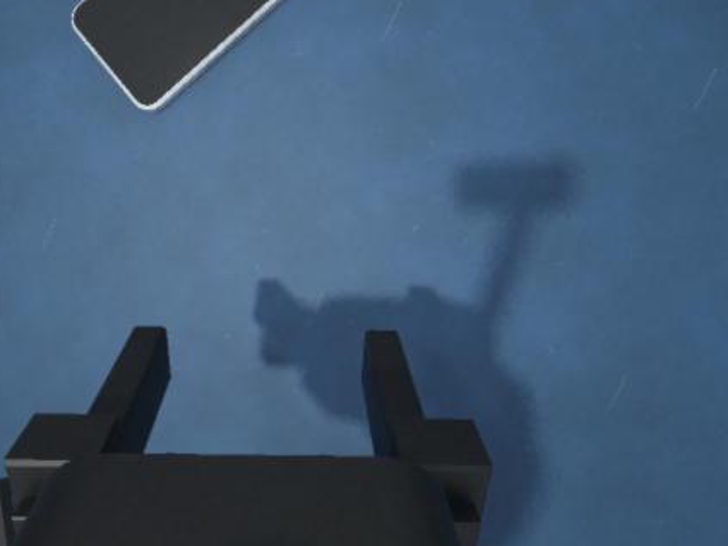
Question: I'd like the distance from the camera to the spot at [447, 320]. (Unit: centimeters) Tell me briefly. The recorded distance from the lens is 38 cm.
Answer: 38 cm from the camera.

